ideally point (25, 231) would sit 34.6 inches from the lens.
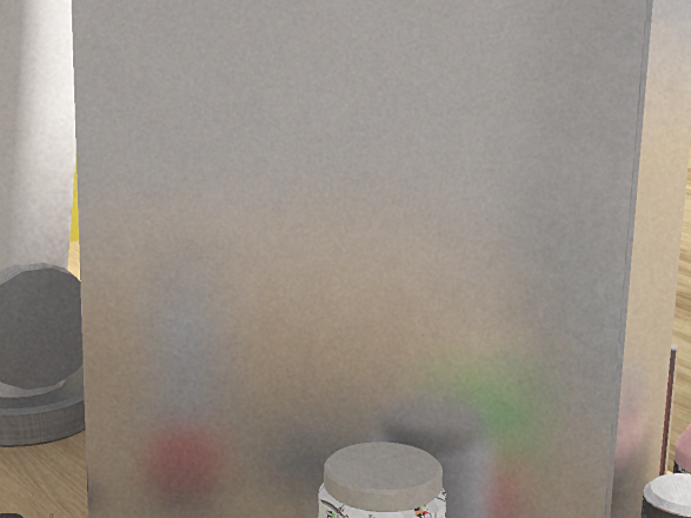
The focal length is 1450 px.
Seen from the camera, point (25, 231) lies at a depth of 47.5 inches.
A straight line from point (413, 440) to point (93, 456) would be 9.9 inches long.
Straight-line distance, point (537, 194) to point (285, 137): 6.6 inches.
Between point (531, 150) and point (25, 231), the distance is 20.1 inches.
